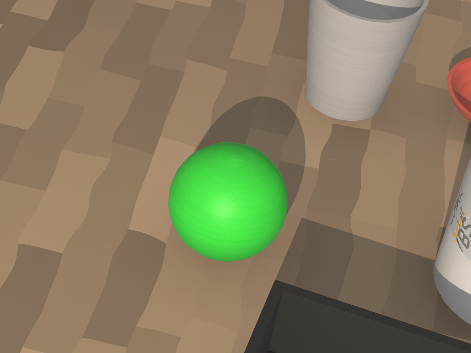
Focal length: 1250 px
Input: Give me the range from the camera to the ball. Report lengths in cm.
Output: 66.7 cm
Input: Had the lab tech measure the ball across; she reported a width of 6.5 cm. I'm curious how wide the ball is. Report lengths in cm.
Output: 6.5 cm
